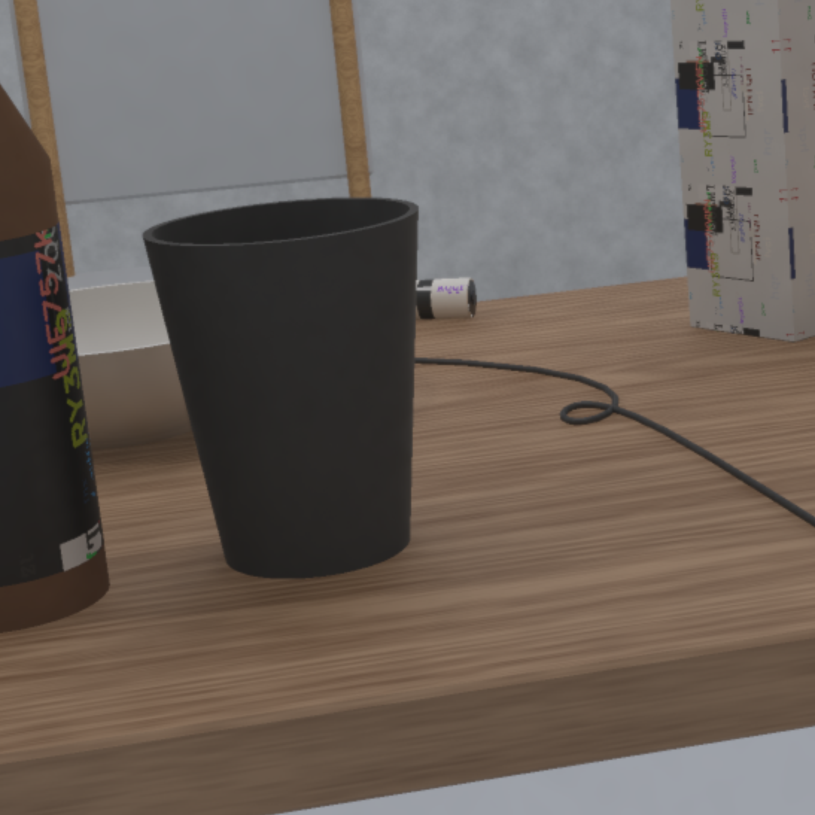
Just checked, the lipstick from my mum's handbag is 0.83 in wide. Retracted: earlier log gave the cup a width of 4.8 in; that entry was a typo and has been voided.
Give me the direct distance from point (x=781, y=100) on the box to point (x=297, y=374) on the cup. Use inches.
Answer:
13.7 in.
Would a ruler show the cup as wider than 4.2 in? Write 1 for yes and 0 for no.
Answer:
0
